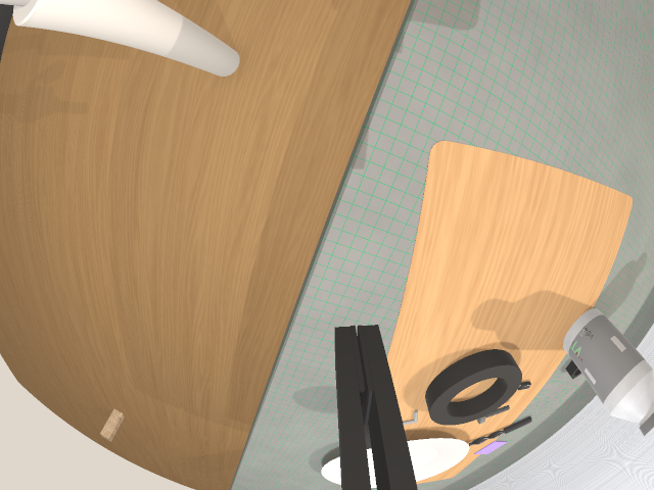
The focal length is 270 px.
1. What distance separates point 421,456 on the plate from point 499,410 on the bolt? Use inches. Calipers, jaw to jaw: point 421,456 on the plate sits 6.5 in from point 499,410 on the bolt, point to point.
It comes to 6.5 in.
